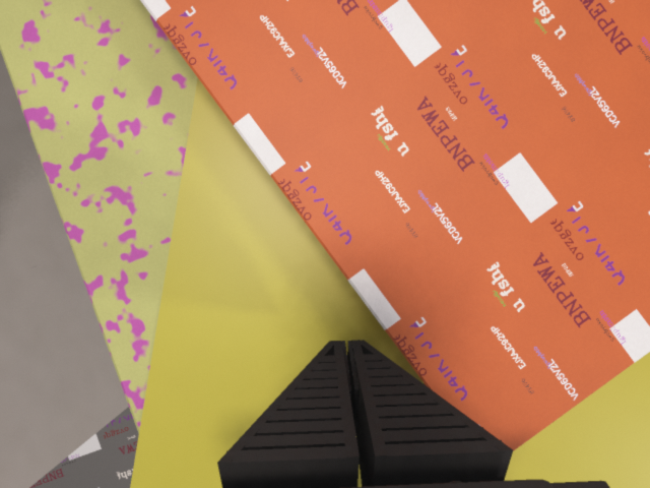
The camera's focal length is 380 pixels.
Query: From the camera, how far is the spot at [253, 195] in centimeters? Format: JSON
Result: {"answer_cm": 15}
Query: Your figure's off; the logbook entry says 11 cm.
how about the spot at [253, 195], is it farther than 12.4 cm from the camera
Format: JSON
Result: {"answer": false}
